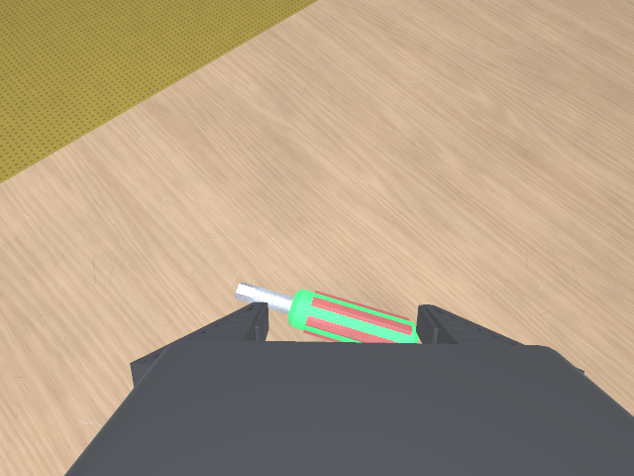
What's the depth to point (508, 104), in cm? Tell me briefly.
It's about 26 cm away.

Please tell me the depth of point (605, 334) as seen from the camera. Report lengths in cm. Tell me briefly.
Close to 19 cm.

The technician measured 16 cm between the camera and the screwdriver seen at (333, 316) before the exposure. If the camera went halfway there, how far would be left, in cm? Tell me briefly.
Going by the figure you gave, it's 8 cm.

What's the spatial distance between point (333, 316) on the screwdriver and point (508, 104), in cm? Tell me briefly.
It comes to 23.1 cm.

